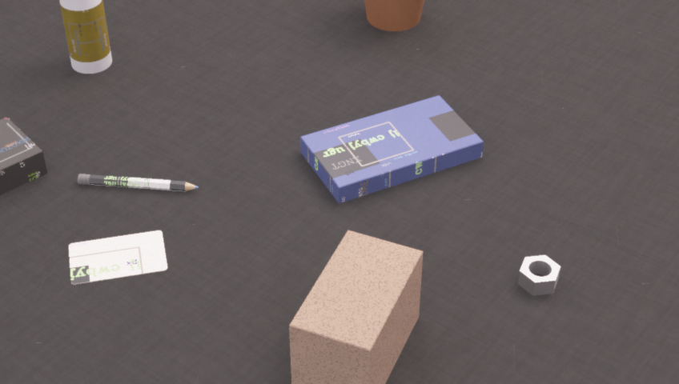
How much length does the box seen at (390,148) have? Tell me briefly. The overall length of the box seen at (390,148) works out to 164 mm.
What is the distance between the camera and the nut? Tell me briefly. The distance from the camera to the nut is 987 mm.
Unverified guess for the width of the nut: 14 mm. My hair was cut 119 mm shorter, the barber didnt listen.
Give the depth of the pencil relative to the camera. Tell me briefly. Measured from the camera, the pencil is 1104 mm away.
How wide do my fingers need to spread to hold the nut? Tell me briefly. Width-wise, the nut comes in at 33 mm.
